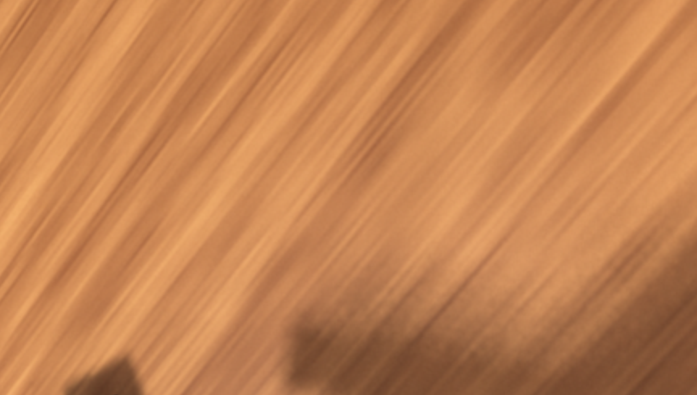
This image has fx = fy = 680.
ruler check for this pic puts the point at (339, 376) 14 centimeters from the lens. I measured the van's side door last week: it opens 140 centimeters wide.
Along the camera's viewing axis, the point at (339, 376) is 14 centimeters out.
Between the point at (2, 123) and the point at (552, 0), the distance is 13.5 centimeters.
